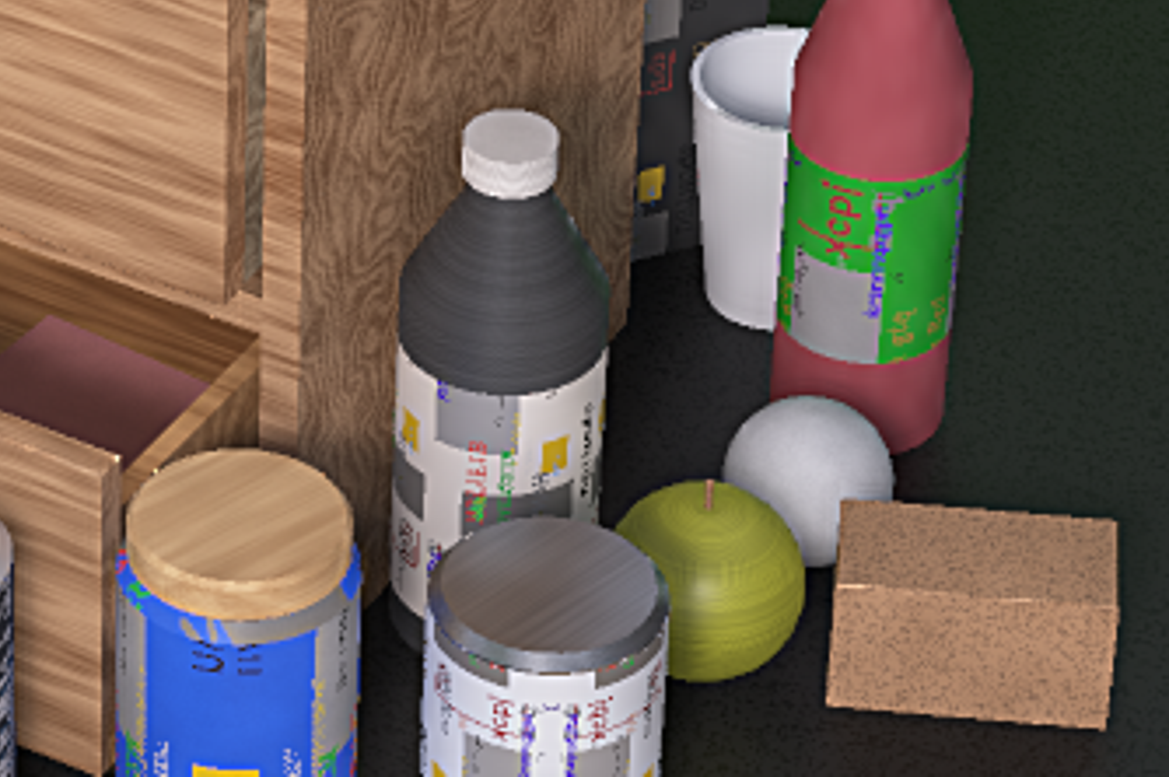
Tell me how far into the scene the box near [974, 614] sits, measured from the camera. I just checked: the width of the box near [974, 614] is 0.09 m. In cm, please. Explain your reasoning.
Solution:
Actual span ~ 9.0 cm (from the question)
Edges: (836, 602), (1115, 625)
Span in the image = sqrt((1115 - 836)**2 + (625 - 602)**2) = 280 px
Focal length ~ 6250 px
Distance from the camera = focal length * actual span / span in the image = 6250 * 9.0 / 280 = 200.9 cm
